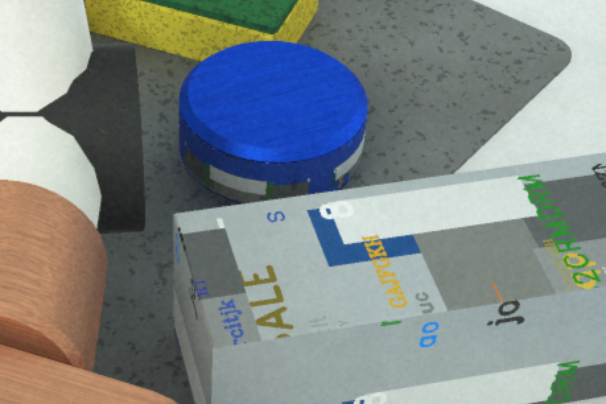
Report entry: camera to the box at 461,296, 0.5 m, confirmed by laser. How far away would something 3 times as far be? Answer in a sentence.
Going by the figure you gave, it's 1.5 m.
